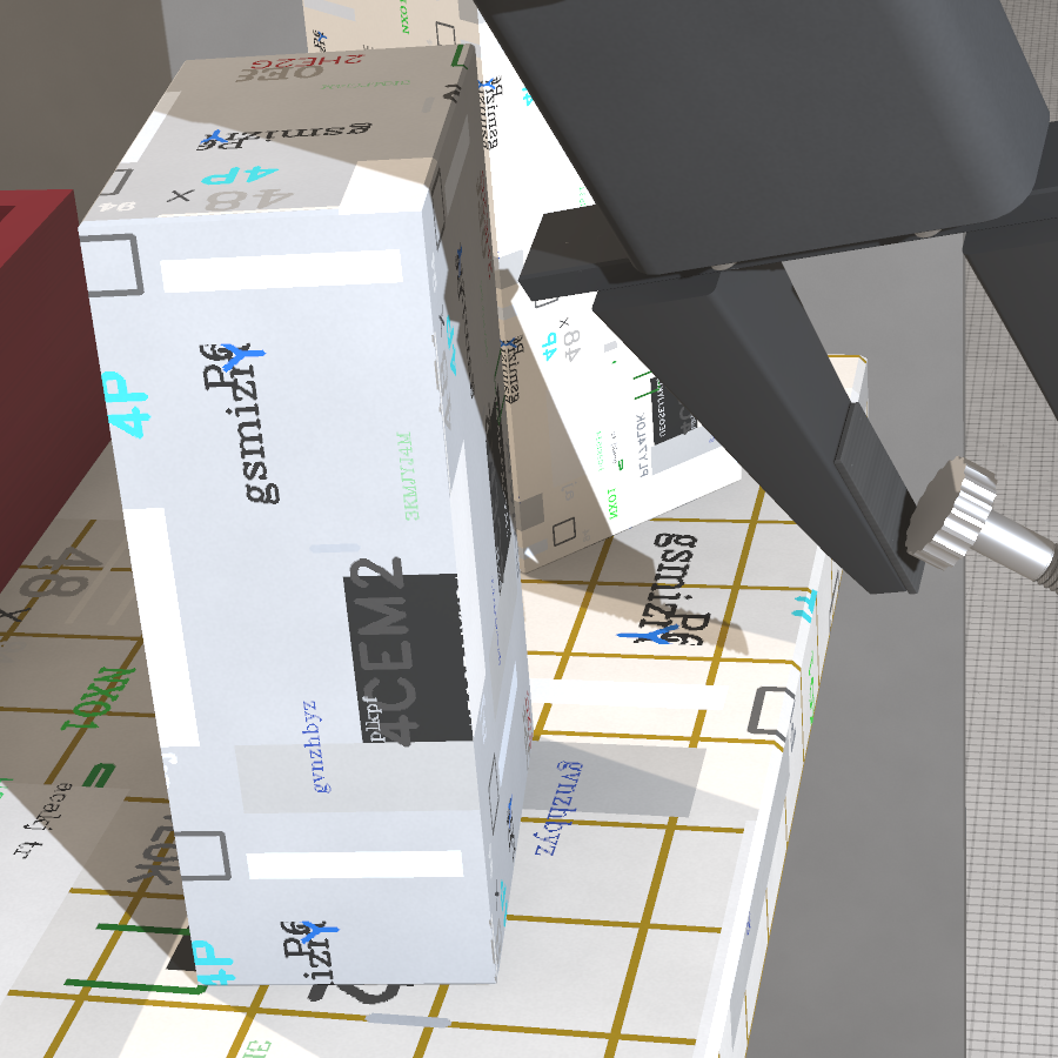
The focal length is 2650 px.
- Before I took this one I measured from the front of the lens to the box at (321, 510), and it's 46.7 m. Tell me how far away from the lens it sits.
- 46.7 m can't be right. It looks like about 46.7 centimeters.
